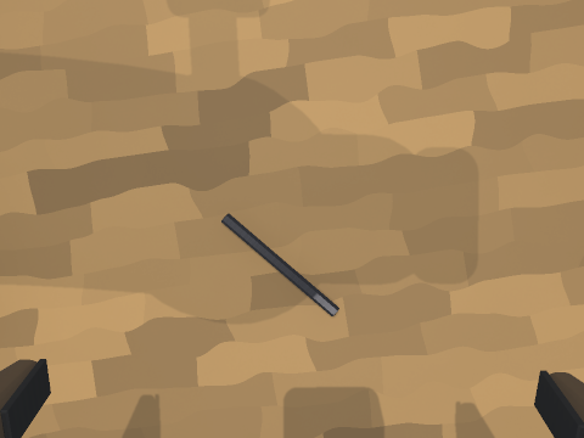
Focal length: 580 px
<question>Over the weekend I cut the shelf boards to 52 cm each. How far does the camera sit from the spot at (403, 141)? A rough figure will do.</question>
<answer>20 cm</answer>
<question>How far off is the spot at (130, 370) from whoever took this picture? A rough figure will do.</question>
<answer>20 cm</answer>
